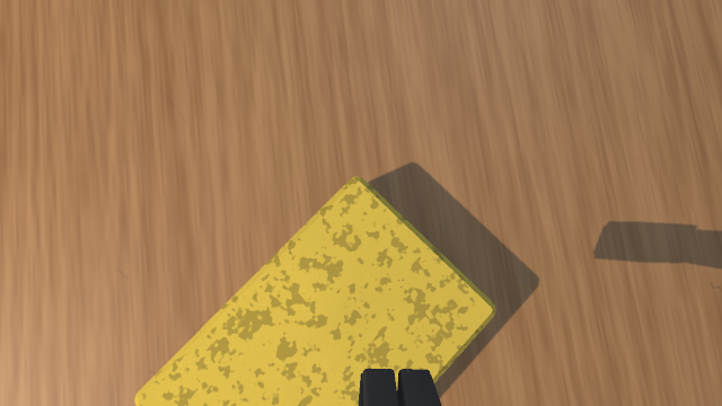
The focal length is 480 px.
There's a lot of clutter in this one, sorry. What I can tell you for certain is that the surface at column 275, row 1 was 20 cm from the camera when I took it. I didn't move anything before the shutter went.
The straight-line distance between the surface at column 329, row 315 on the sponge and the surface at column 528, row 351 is 8.1 cm.
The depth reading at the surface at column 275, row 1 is 20 cm.
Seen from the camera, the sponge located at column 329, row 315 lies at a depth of 15.7 cm.
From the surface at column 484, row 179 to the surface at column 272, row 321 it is 9.9 cm.
